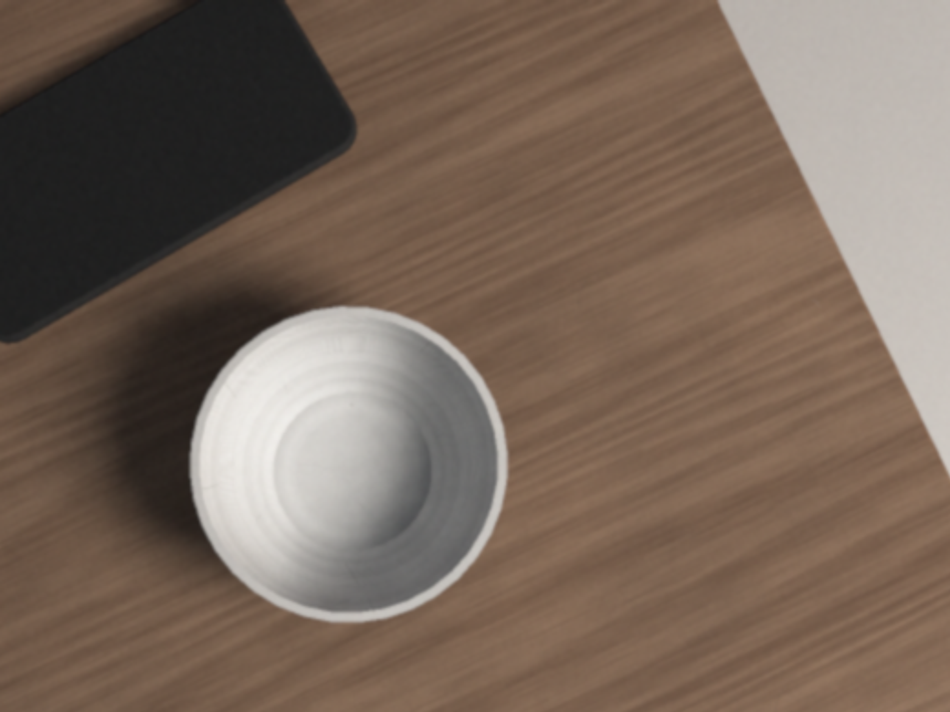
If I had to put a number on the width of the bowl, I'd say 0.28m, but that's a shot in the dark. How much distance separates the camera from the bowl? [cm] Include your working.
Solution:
Real span ≈ 10.3 cm
Edges: (191, 452), (505, 476)
Apparent span = √((505 - 191)² + (476 - 452)²) = 315 px
Focal length ≈ 2090 px
Depth = focal length · real span / apparent span = 2090 · 10.3 / 315 = 68.3 cm
